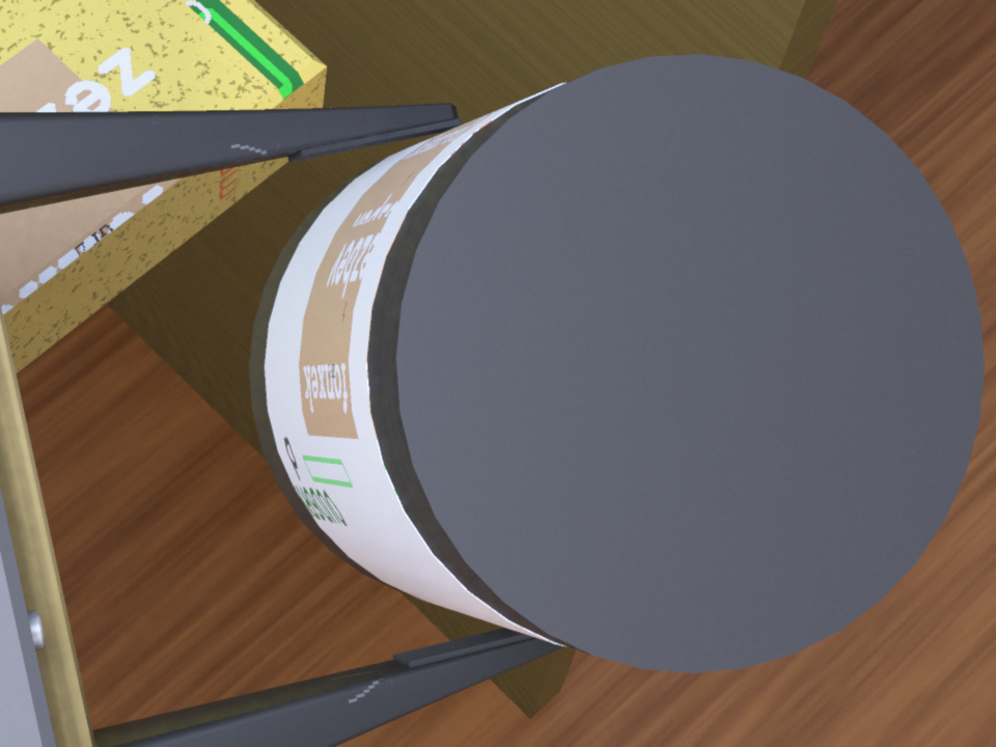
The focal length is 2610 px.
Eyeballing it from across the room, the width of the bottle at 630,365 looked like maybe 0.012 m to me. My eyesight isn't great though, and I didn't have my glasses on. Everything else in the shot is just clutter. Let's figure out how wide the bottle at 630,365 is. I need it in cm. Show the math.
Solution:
Distance from the camera ~ 28.3 cm
Endpoints: (510, 104), (745, 668)
Size in pixels = sqrt((745 - 510)**2 + (668 - 104)**2) = 611 px
Physical size = distance from the camera * size in pixels / focal length = 28.3 * 611 / 2610 = 6.6 cm
